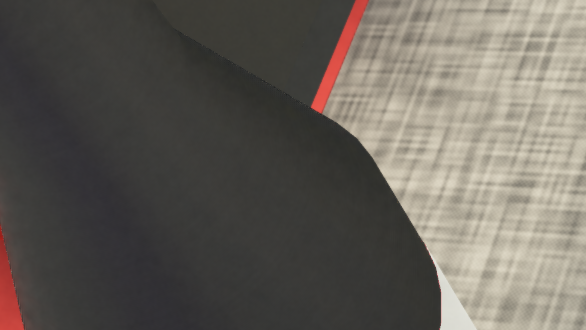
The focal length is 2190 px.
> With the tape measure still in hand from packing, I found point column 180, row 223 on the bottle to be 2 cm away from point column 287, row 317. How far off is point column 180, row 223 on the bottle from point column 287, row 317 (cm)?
2 cm.
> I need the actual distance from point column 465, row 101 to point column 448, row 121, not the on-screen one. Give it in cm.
~0.6 cm.
